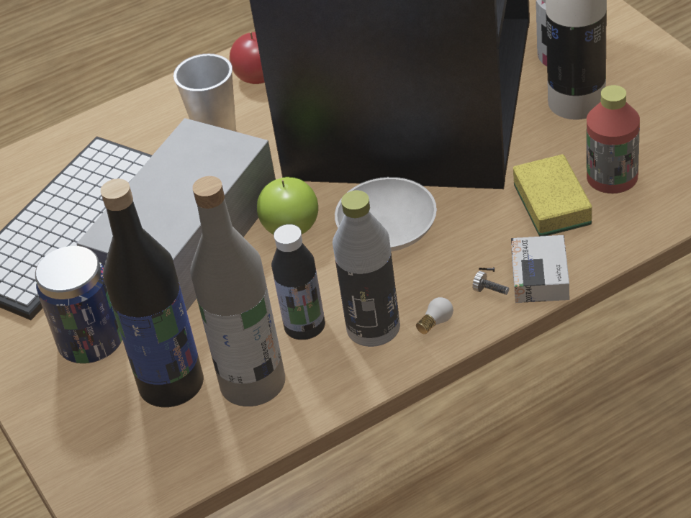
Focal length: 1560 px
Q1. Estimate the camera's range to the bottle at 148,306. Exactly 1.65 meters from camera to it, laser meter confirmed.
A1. 1.65 meters.

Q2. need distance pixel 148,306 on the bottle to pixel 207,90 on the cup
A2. About 0.43 meters.

